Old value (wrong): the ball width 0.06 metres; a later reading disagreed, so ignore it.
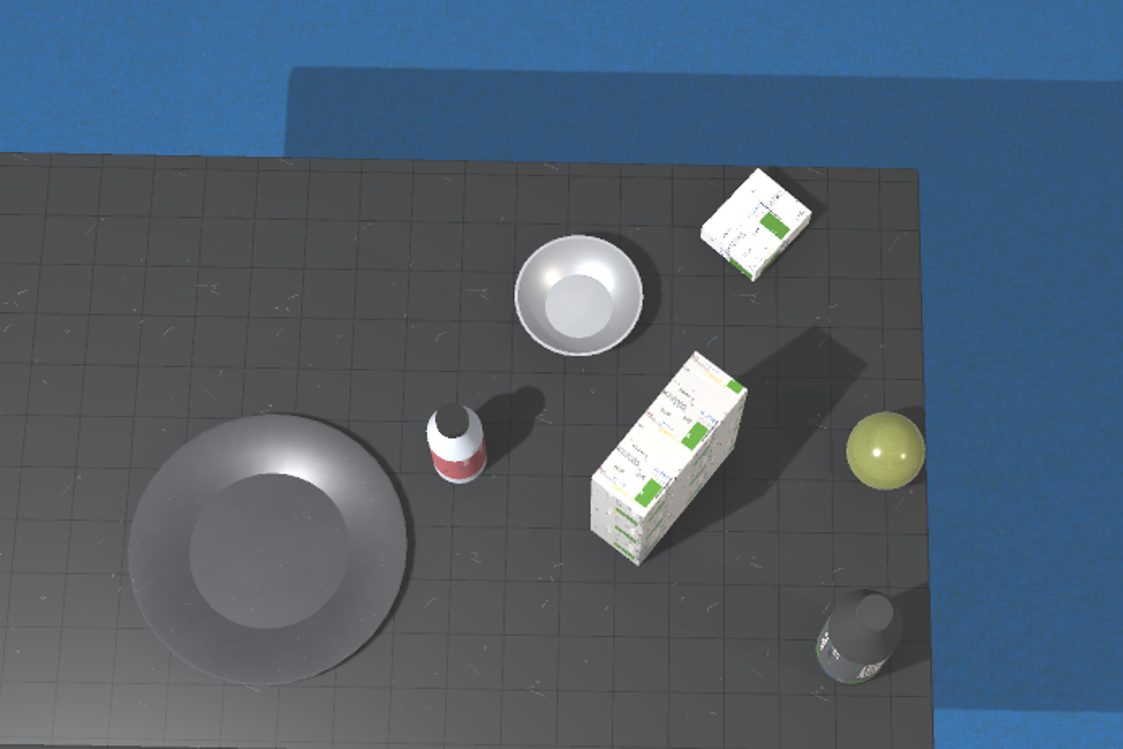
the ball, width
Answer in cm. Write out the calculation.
Distance ≈ 198.7 cm
Endpoints: (847, 451), (924, 451)
Size in pixels = 924 - 847 = 77 px
Focal length ≈ 2130 px
Physical size = distance × size in pixels / focal length = 198.7 × 77 / 2130 = 7.2 cm
